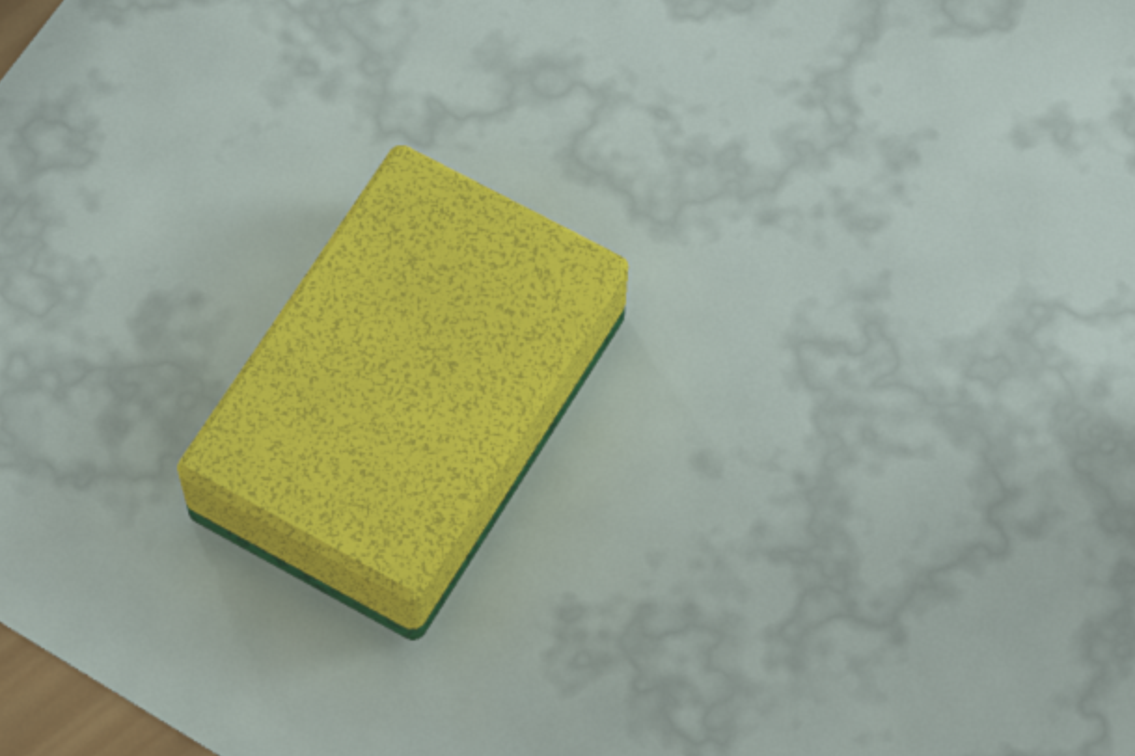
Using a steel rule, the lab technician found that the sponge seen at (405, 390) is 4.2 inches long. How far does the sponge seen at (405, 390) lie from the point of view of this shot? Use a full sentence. The distance between the lens and the sponge seen at (405, 390) is 28.1 inches.
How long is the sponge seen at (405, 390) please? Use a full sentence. The longest visible dimension of the sponge seen at (405, 390) is 4.2 inches.
